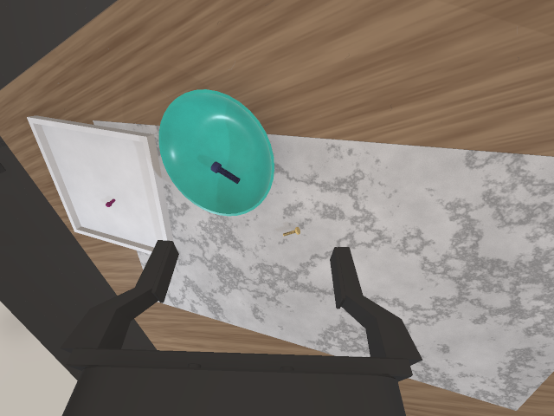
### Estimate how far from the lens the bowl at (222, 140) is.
approx. 29.5 cm

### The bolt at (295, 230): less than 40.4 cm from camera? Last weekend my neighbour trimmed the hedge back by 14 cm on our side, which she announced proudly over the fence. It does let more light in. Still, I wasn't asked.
yes

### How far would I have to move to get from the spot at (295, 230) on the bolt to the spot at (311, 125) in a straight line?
approx. 12.7 cm

